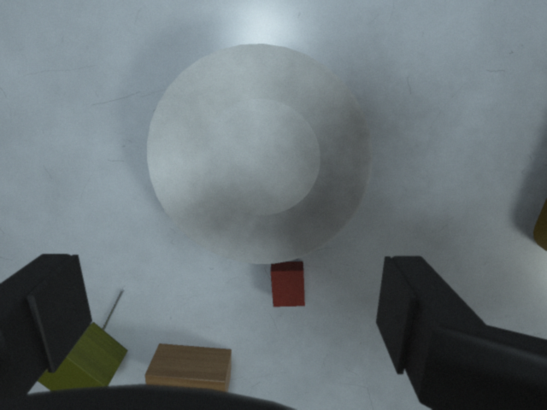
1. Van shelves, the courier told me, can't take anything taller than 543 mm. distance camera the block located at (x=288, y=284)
312 mm.
